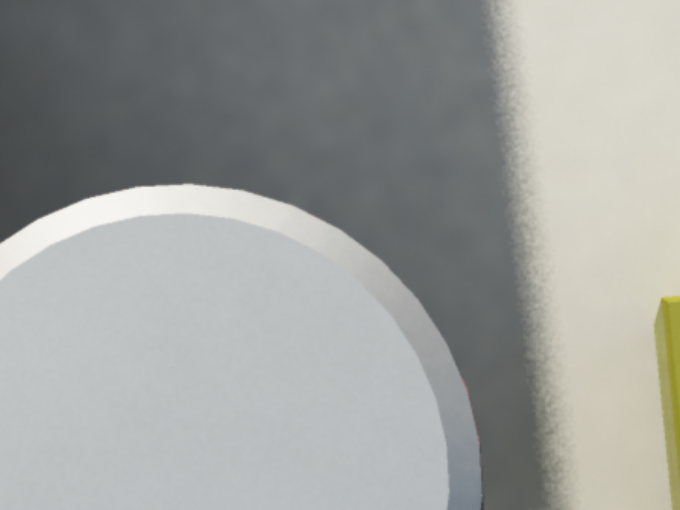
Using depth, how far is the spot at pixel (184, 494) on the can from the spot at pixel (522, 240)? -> 126 millimeters
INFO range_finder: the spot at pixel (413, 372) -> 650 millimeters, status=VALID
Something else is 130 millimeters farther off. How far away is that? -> 780 millimeters
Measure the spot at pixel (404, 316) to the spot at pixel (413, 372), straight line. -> 7 millimeters
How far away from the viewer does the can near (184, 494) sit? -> 649 millimeters
